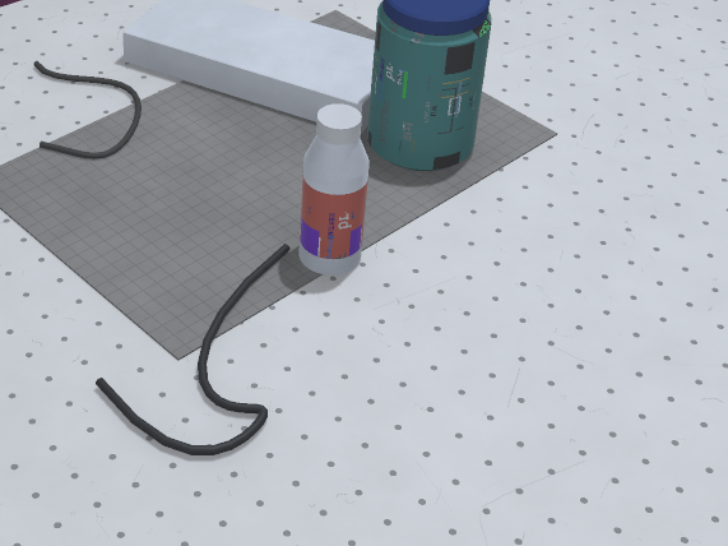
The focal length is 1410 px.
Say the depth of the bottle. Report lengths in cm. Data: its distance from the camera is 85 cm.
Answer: 85
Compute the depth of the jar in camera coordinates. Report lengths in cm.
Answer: 91.9
